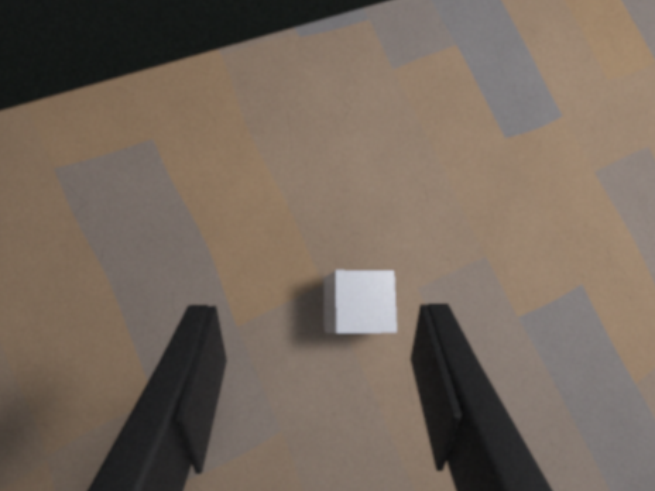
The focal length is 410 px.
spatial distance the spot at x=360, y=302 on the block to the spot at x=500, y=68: 7.5 inches
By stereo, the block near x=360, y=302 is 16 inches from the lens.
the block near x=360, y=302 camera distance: 16 inches
